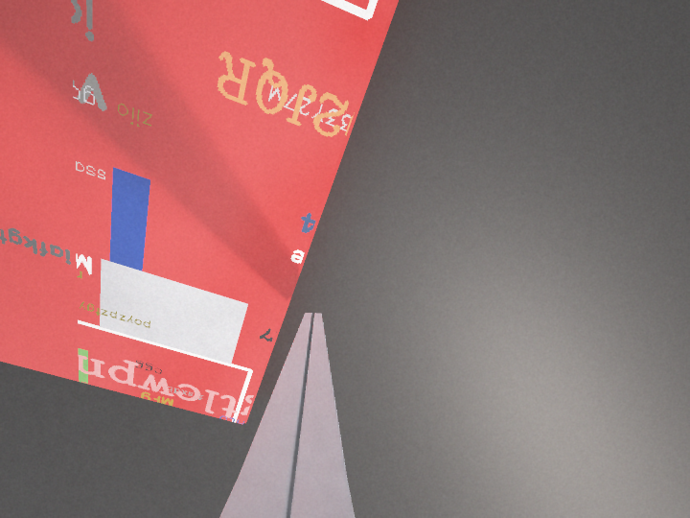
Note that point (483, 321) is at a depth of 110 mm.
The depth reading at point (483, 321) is 110 mm.
